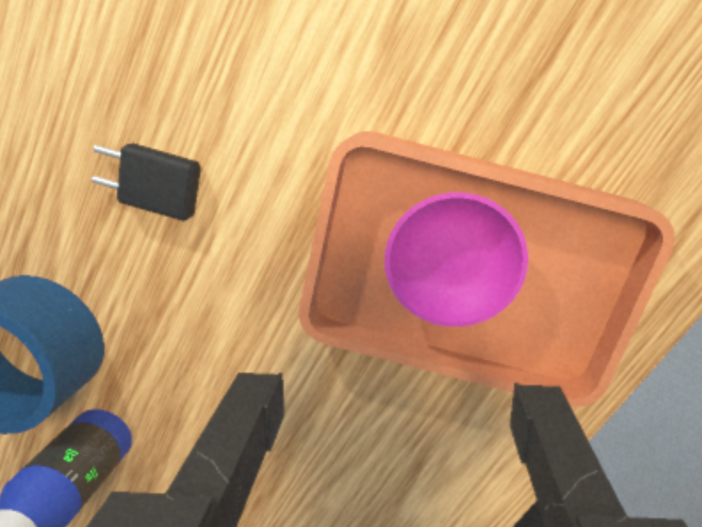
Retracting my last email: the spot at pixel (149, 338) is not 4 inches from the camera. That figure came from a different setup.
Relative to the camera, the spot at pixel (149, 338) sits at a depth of 14 inches.
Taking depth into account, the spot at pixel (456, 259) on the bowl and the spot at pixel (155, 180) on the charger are 7 inches apart.
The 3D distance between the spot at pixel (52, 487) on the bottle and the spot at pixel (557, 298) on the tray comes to 13 inches.
